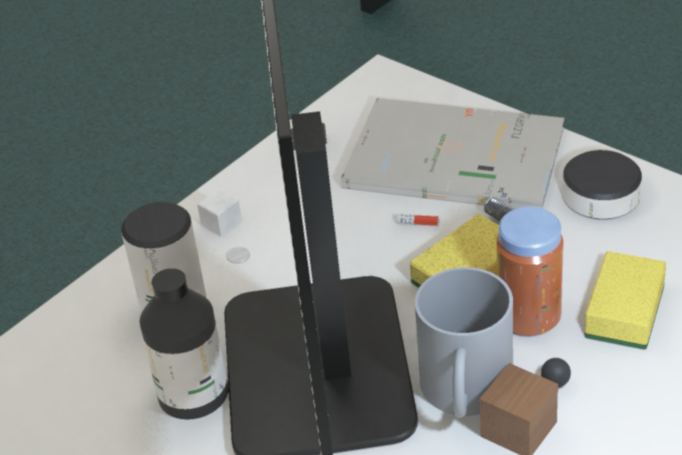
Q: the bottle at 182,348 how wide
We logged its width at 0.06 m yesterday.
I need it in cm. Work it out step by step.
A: Physical span ≈ 6.0 cm (given)
There's nothing to calculate: the width is 6.0 cm.
